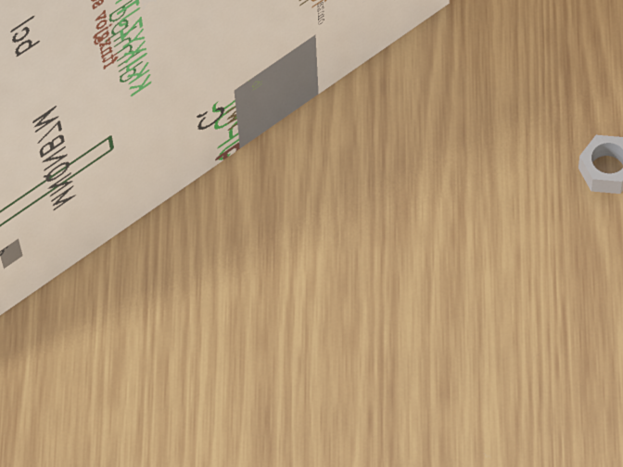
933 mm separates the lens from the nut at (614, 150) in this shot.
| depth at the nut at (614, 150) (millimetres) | 933 |
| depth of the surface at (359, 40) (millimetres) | 940 |
